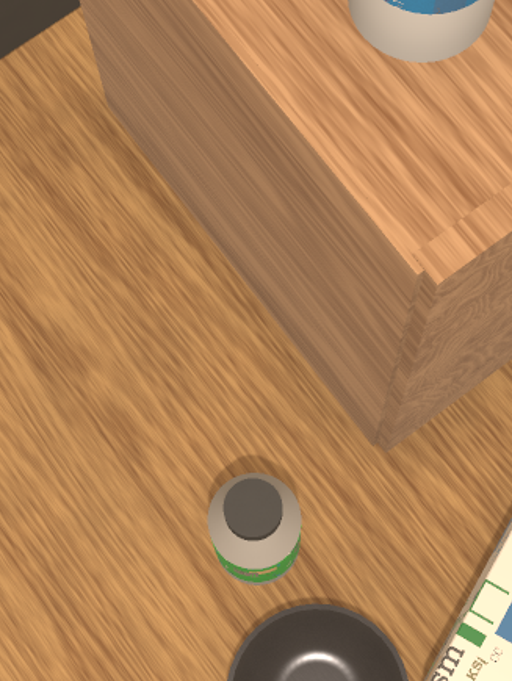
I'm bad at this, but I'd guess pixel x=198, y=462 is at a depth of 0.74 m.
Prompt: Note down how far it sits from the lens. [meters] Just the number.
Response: 0.87

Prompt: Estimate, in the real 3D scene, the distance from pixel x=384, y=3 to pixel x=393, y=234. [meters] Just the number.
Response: 0.089

